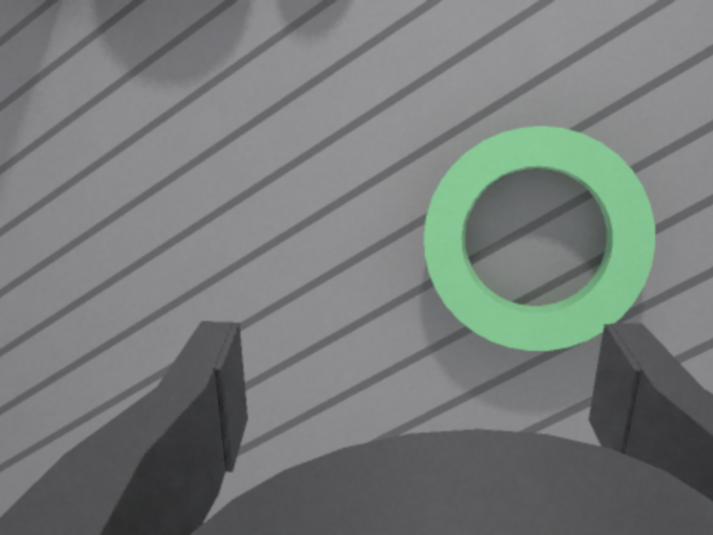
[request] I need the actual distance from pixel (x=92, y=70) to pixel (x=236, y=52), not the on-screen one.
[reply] 9.6 cm.
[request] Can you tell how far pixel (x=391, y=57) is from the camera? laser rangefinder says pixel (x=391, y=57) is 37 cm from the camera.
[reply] 37 cm.
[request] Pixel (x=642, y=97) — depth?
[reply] 34.1 cm.
